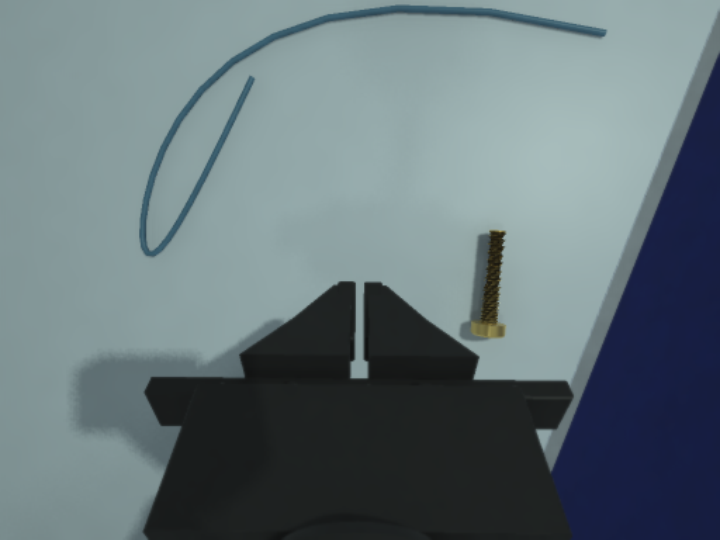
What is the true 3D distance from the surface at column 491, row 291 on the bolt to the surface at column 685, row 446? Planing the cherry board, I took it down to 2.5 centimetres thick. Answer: 52.7 centimetres
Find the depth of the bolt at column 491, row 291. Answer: 23.7 centimetres
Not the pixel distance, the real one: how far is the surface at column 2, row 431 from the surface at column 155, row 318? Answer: 12.9 centimetres
